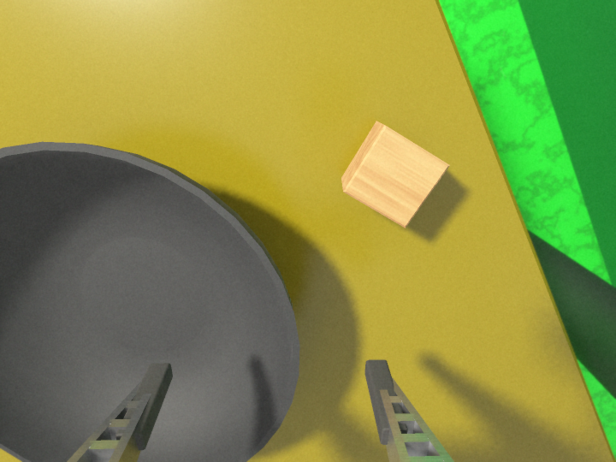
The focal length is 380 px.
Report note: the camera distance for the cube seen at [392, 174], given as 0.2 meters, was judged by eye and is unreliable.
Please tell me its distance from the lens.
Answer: Around 0.151 meters
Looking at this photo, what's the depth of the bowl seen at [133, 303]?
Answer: Around 0.208 meters
